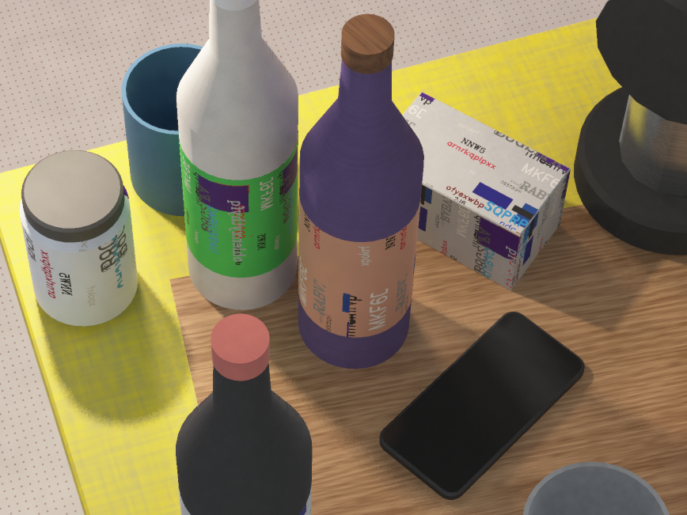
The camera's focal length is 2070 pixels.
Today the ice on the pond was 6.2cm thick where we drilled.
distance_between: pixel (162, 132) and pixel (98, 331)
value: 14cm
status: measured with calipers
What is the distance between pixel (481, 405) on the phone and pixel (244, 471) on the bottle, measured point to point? 29.1cm
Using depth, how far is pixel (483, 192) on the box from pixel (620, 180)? 10.7cm
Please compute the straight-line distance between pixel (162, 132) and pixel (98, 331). 14cm
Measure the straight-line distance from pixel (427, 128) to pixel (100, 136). 108.8cm
